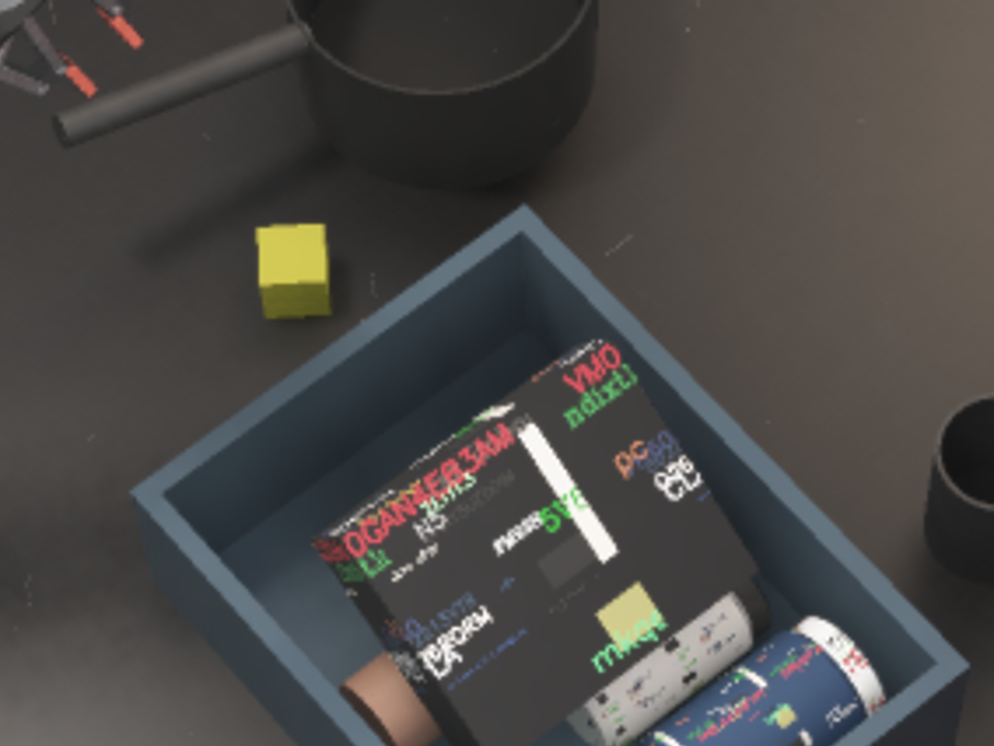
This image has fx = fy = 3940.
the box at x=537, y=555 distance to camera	223 cm
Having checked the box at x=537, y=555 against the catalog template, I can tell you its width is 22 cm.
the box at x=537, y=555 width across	22 cm
